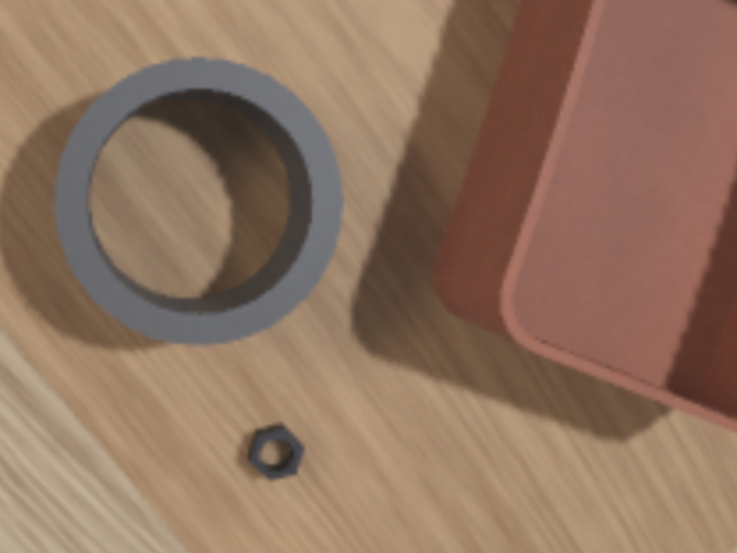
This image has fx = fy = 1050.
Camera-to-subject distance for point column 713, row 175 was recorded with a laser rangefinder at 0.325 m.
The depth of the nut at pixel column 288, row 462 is 0.298 m.
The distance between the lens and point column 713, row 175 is 0.325 m.
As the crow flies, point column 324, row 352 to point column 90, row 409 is 0.069 m.
